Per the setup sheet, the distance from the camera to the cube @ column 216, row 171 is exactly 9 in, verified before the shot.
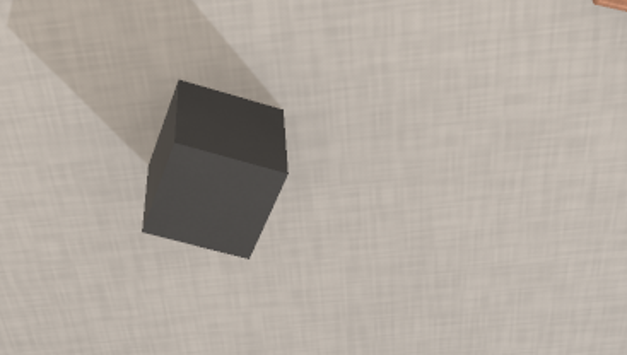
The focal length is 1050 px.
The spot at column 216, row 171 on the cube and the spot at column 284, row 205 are 1.7 in apart.
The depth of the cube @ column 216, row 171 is 9 in.
